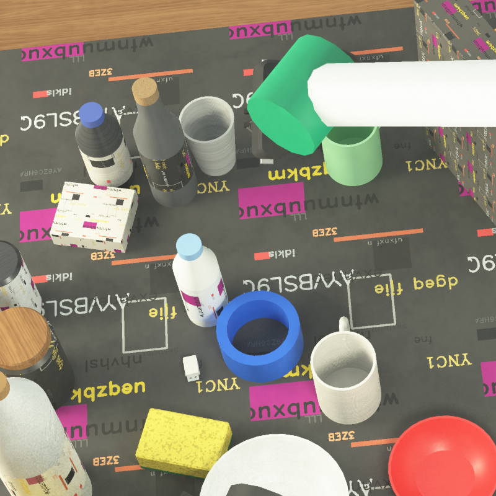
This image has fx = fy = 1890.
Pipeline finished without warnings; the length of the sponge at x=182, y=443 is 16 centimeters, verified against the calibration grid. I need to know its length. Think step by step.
True size ≈ 16.0 cm (given)
So the length is 16.0 cm.
